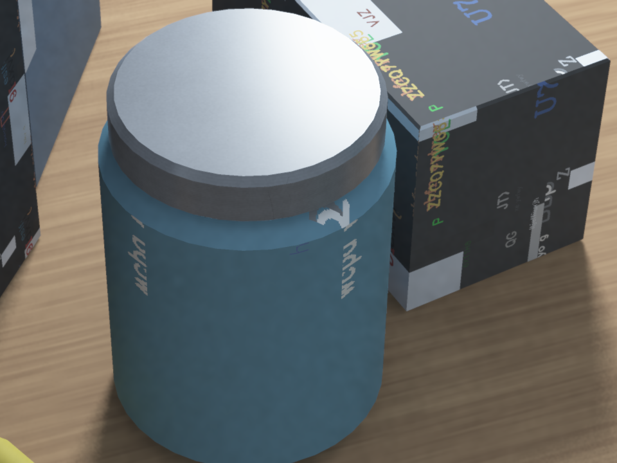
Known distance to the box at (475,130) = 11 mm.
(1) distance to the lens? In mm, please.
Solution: I think there's been a mix-up: it looks like 561 mm, not 11 mm.
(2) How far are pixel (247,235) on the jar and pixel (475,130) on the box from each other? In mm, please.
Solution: ~101 mm
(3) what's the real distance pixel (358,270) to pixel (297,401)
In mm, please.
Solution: About 43 mm apart.
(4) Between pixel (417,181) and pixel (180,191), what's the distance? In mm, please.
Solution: It's about 100 mm.
